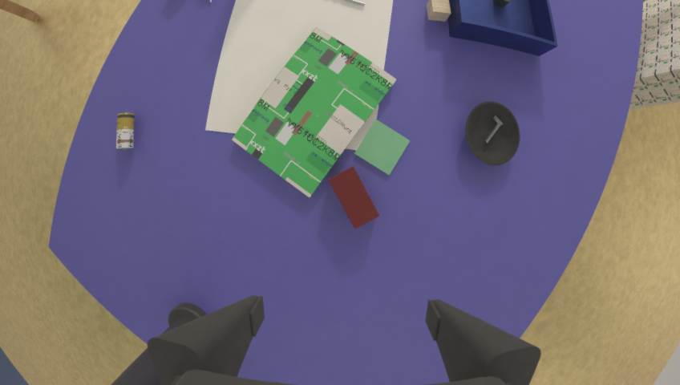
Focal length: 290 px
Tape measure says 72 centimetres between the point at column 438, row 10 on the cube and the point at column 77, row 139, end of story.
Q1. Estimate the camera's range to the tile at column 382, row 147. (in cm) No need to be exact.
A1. Approx. 42 centimetres

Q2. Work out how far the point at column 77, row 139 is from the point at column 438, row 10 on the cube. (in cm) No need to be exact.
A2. 72 centimetres

